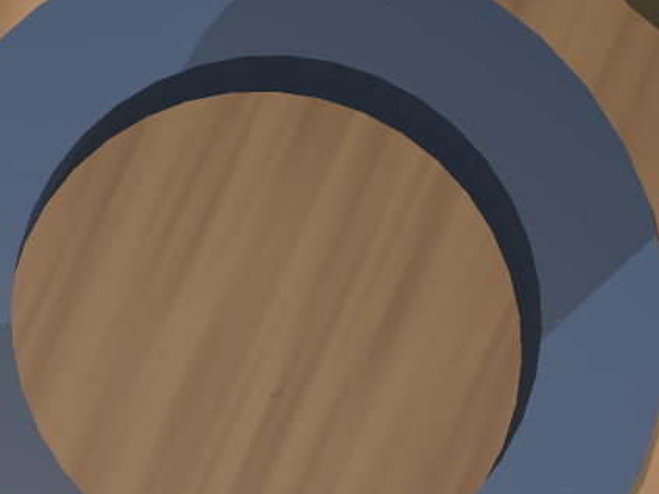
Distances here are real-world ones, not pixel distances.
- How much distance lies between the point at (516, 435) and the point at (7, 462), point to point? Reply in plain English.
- Somewhere around 73 millimetres.
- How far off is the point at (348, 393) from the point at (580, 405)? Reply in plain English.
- Roughly 40 millimetres.
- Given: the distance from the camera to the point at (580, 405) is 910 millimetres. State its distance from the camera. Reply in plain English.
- 910 millimetres, as you mentioned.
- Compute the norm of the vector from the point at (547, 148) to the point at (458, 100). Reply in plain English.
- It comes to 15 millimetres.
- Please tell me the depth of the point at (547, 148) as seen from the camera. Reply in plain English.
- The camera is 917 millimetres from the point at (547, 148).
